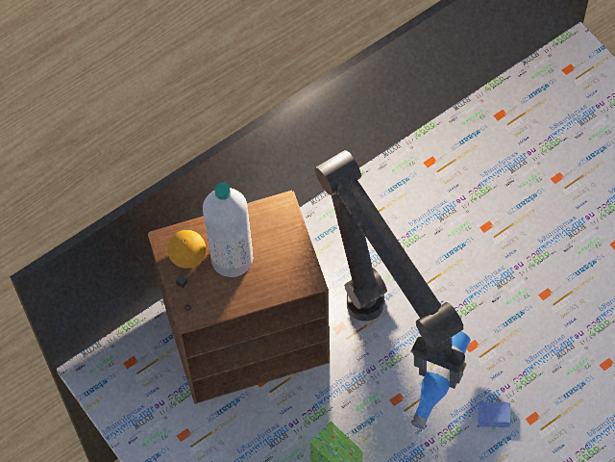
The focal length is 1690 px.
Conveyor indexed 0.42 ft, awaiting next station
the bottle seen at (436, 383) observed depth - 12.1 ft
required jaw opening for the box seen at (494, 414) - 0.2 ft
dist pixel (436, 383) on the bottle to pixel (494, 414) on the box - 0.6 ft
